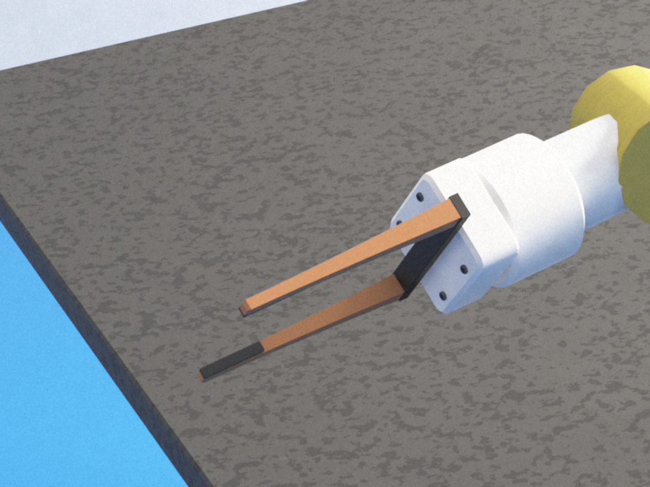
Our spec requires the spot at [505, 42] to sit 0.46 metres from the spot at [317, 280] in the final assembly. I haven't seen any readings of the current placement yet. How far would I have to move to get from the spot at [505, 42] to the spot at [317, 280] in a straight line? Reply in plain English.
approx 0.94 metres
